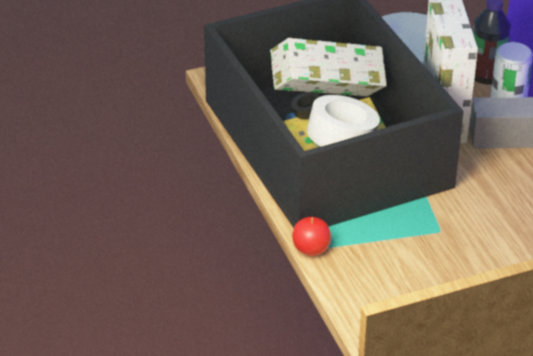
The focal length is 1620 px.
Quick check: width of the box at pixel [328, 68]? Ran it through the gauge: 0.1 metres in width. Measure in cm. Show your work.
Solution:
Actual span = 10.0 cm (as stated)
There's nothing to calculate: the width is 10.0 cm.
